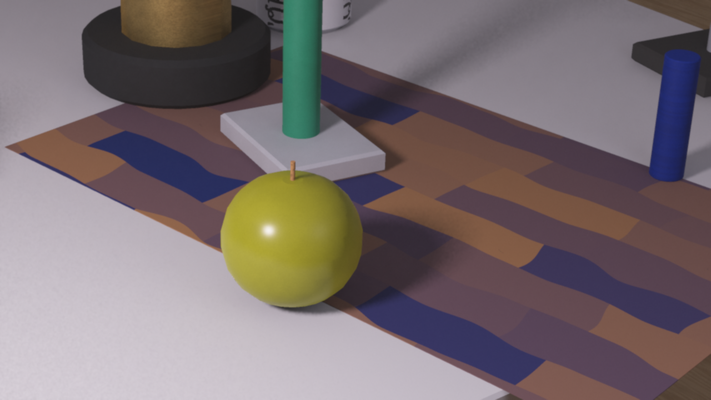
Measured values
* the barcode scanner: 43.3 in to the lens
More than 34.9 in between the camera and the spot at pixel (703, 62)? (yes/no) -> Yes
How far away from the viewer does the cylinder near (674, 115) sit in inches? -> Roughly 35.1 in
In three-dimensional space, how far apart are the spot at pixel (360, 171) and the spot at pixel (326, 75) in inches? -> Roughly 6.5 in
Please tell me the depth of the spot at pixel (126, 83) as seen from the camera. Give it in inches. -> Roughly 38.6 in
